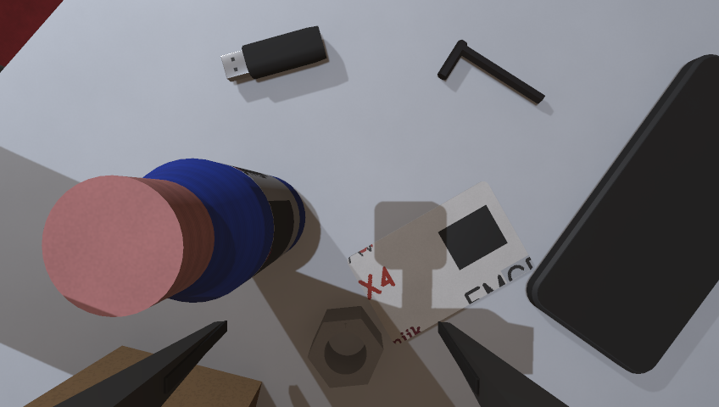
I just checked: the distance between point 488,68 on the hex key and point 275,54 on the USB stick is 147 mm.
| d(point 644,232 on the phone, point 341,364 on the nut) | 227 mm. |
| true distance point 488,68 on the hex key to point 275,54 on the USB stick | 147 mm. |
